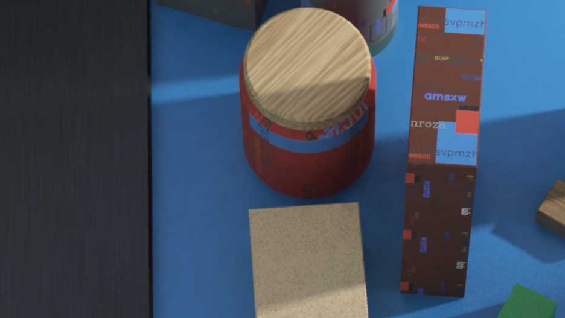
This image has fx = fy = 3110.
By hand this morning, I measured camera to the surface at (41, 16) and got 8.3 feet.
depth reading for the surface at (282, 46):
7.8 feet
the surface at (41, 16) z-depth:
8.3 feet
